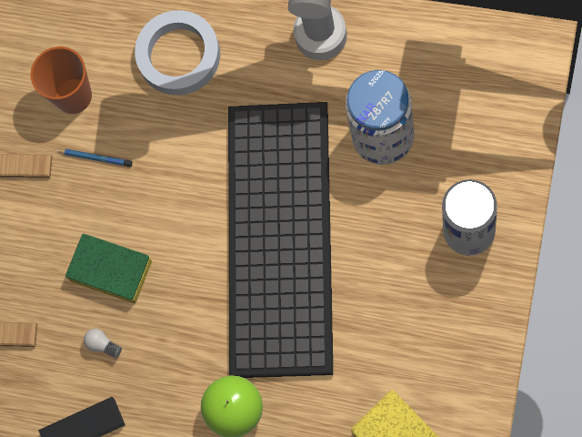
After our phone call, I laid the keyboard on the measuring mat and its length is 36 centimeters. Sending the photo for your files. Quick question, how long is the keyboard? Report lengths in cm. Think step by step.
Actual size ≈ 36.0 cm (given)
No estimate is needed, so the answer is 36.0 cm.
